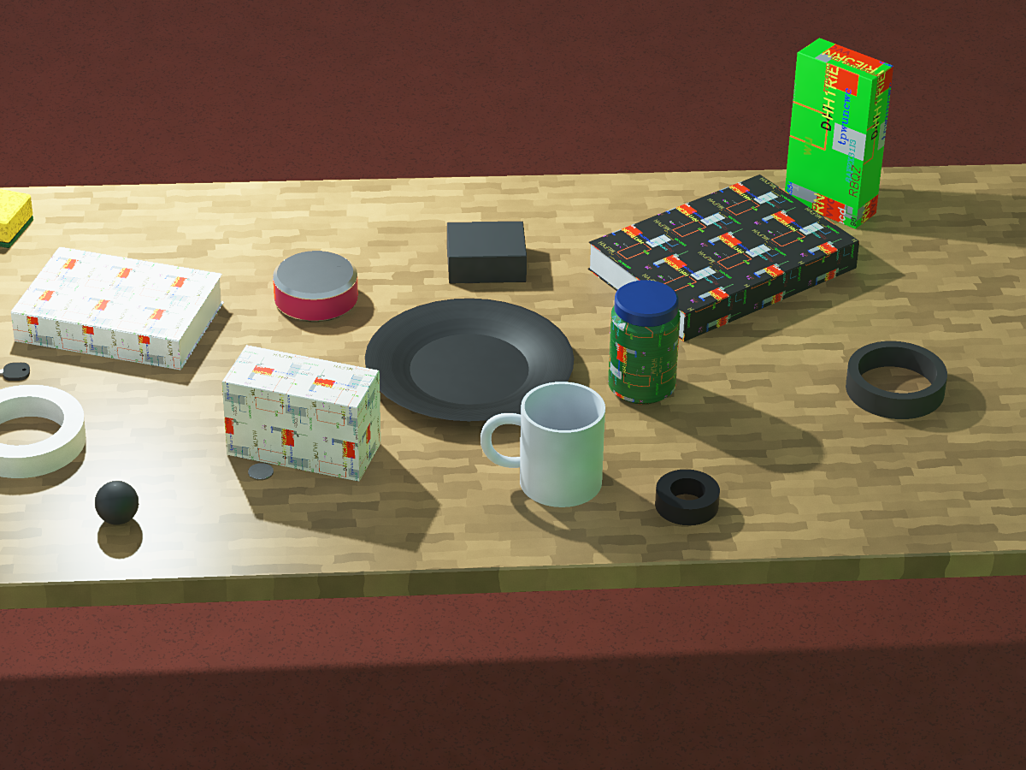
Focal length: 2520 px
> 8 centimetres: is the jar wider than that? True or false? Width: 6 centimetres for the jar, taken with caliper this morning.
false
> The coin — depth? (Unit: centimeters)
~216 centimetres
